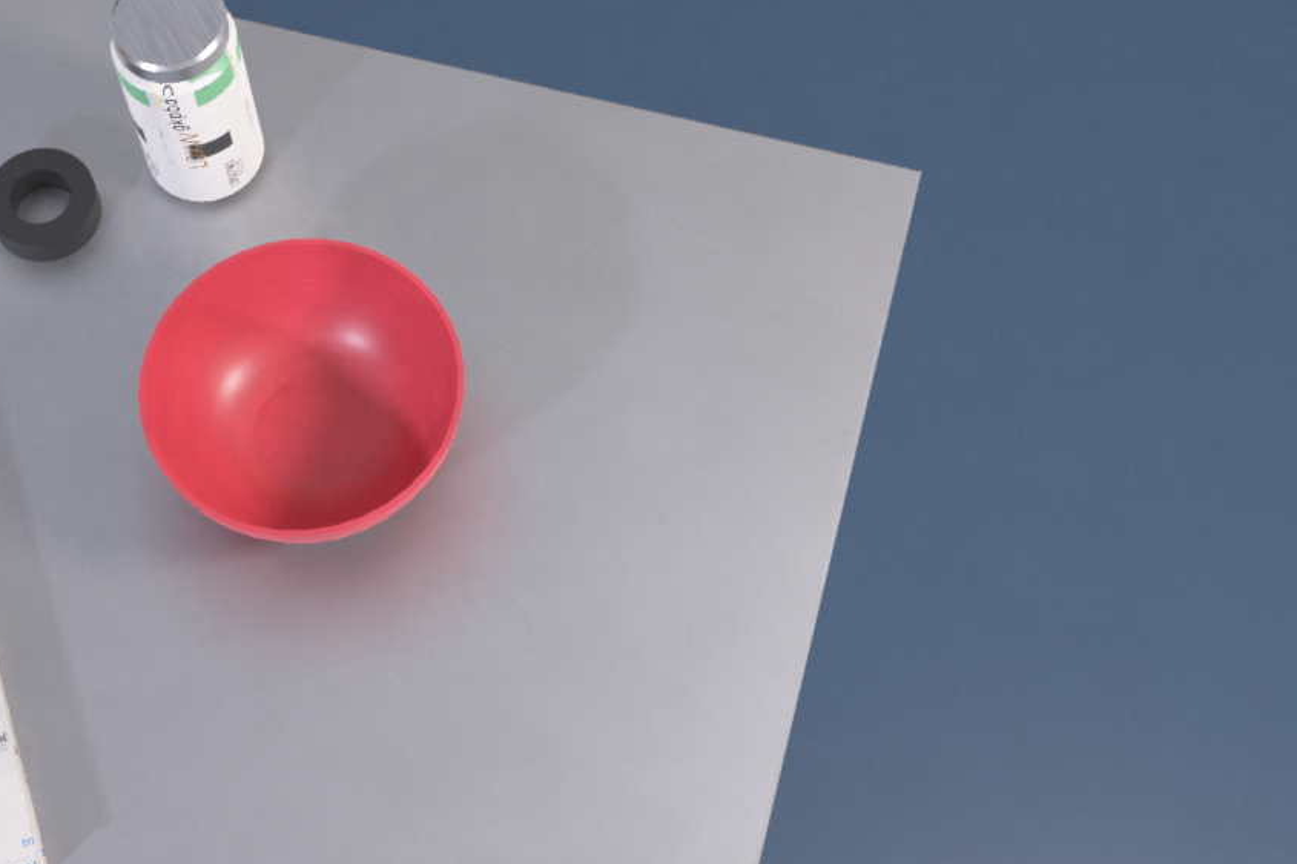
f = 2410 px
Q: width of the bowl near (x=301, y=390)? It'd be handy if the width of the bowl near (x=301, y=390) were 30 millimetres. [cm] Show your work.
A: Depth ≈ 117.9 cm
Endpoints: (190, 501), (415, 276)
Apparent size = sqrt((415 - 190)^2 + (501 - 276)^2) = 318 px
Actual size = depth * apparent size / focal length = 117.9 * 318 / 2410 = 15.6 cm
